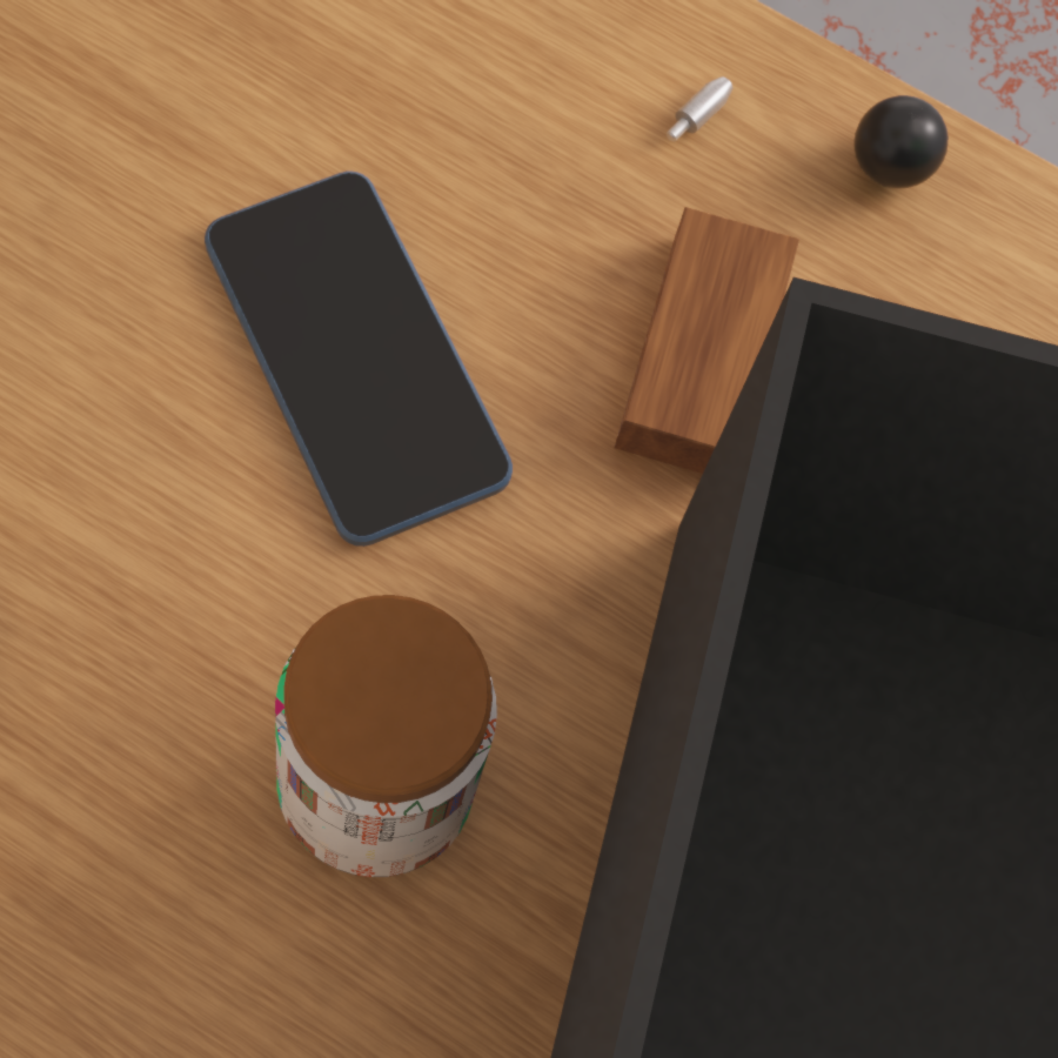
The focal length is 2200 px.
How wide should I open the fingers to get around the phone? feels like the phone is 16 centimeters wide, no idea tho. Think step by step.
Depth ≈ 91.7 cm
Edges: (274, 394), (439, 317)
Size in the image = √((439 - 274)² + (394 - 317)²) = 182 px
Actual size = depth × size in the image / focal length = 91.7 × 182 / 2200 = 7.6 cm
